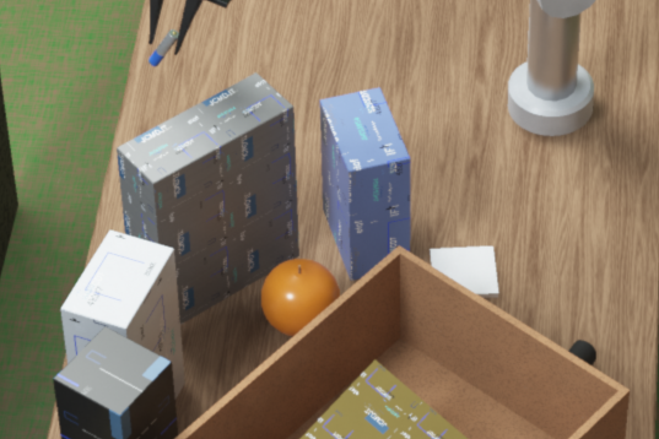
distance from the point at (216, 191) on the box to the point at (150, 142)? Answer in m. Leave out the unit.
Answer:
0.08
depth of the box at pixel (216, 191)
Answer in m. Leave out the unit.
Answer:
2.57
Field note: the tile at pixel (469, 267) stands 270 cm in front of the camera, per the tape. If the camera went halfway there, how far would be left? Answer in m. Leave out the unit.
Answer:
1.35
